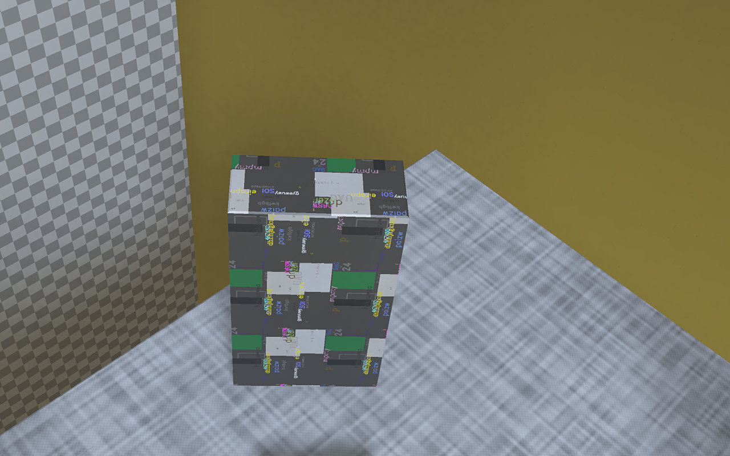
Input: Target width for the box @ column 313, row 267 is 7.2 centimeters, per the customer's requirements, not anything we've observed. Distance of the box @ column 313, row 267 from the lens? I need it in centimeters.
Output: about 46.6 cm
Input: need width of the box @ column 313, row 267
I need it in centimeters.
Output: about 8.8 cm
